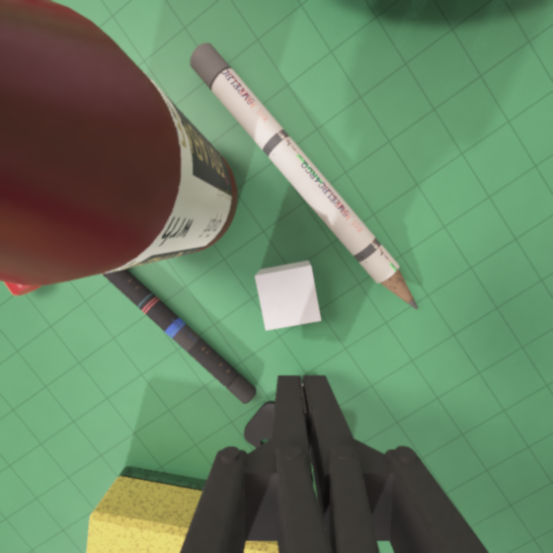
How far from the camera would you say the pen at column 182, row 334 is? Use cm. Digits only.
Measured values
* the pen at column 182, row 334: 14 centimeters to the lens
14
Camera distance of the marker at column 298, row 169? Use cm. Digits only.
13
